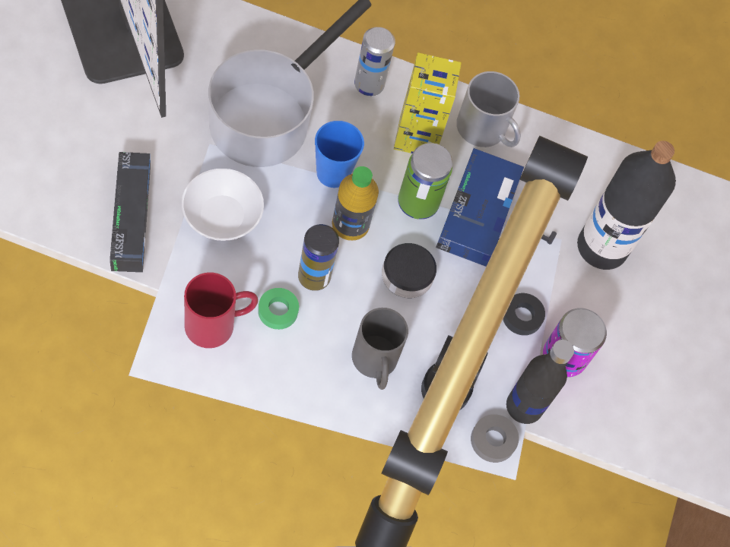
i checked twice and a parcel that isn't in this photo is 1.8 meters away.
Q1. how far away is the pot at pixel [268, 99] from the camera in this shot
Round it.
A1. 2.2 meters

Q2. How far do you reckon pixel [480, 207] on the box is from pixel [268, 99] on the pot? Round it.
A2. 0.4 meters

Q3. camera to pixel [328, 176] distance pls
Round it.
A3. 2.1 meters

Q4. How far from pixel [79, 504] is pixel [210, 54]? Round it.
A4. 0.9 meters

